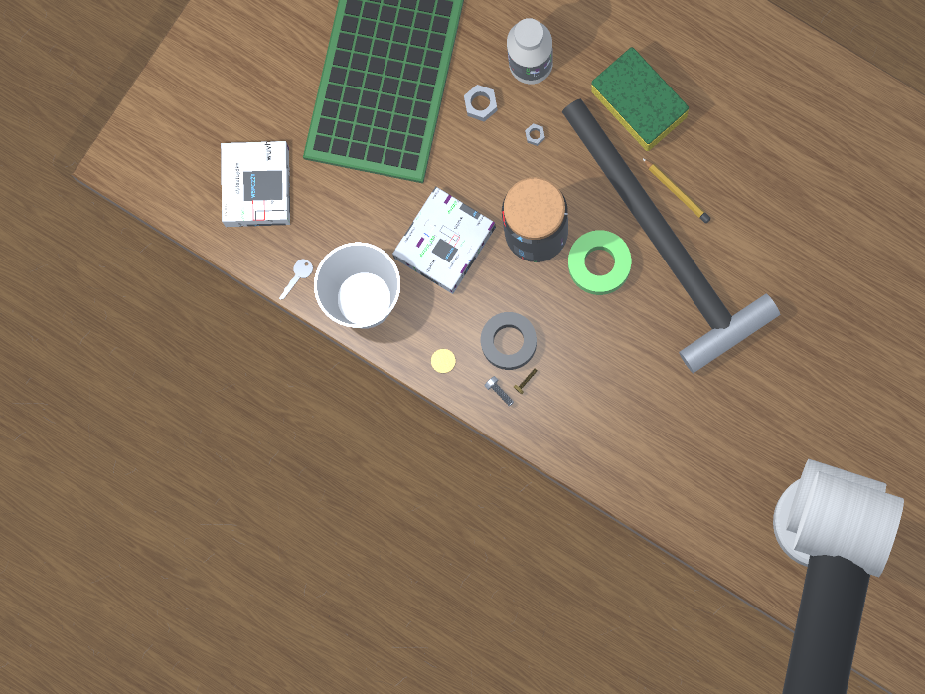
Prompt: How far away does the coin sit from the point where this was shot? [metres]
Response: 2.59 m.

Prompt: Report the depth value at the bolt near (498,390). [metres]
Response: 2.57 m.

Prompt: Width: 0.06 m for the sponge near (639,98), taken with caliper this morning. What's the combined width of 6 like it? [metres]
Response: 0.36 m.

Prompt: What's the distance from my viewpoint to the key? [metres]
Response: 2.43 m.

